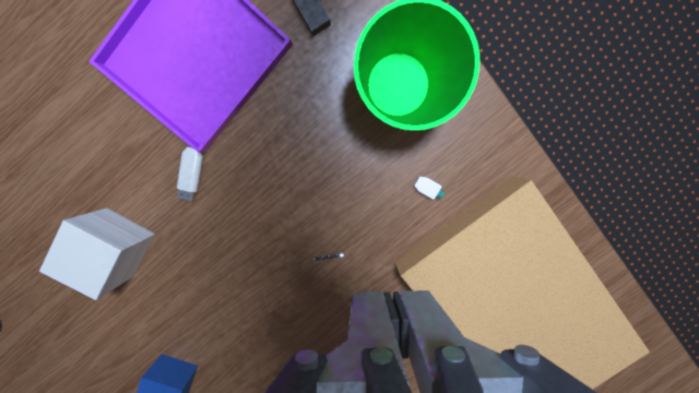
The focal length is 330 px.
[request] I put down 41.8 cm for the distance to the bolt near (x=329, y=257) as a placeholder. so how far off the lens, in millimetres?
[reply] 323 mm.
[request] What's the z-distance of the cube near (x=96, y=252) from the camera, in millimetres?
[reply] 271 mm.
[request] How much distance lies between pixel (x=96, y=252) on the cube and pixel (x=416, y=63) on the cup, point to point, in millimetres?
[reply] 317 mm.
